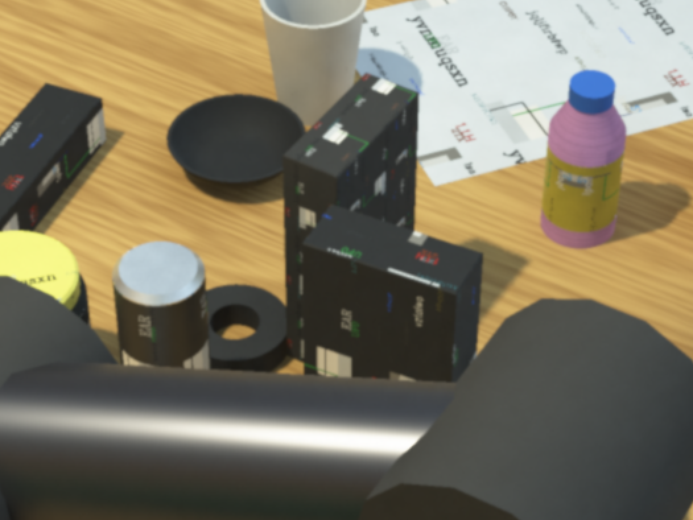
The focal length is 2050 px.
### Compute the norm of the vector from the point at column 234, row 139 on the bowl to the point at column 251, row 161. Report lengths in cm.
2.8 centimeters.

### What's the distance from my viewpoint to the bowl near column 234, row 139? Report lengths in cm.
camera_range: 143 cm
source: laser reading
143 centimeters.

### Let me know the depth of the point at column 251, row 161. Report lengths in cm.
141.2 centimeters.

